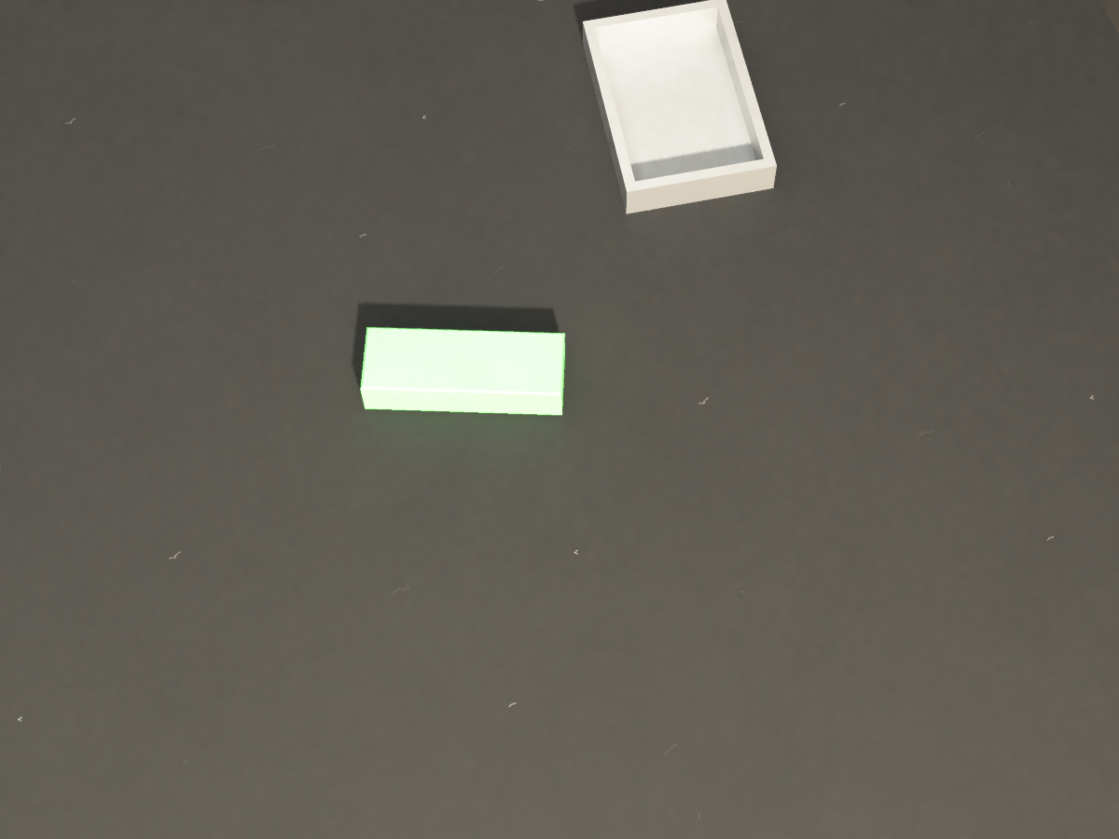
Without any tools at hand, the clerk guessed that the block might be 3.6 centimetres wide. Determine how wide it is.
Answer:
3.3 centimetres.
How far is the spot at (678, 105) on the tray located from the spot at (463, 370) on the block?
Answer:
16.9 centimetres.
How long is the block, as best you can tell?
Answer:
8.1 centimetres.
